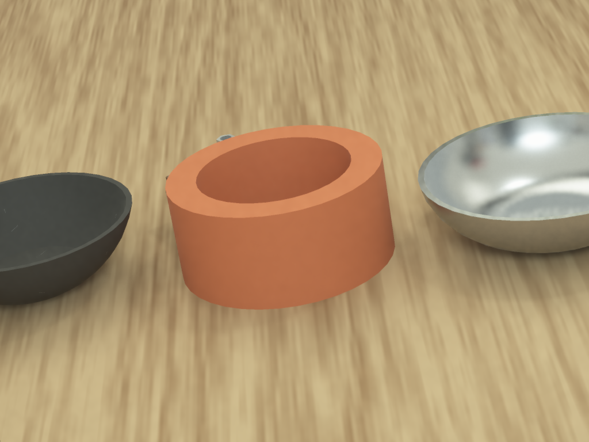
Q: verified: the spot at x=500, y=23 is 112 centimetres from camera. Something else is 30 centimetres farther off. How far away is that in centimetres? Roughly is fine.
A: It works out to 142 centimetres.
